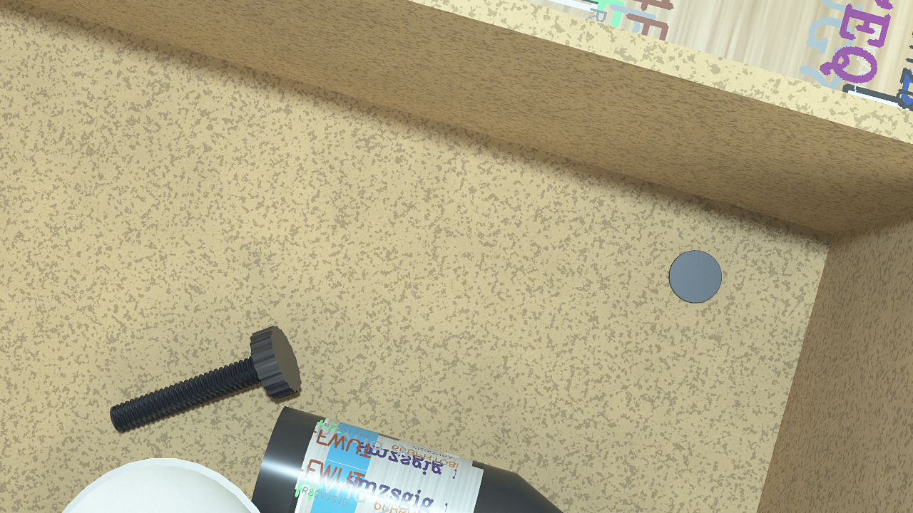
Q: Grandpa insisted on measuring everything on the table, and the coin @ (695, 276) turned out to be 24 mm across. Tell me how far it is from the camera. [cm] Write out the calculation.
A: Actual span ≈ 2.4 cm, as given
Edges: (668, 276), (721, 276)
Apparent span = 721 − 668 = 53 px
Focal length ≈ 1480 px
Depth = focal length × actual span ÷ apparent span = 1480 × 2.4 ÷ 53 = 67.0 cm
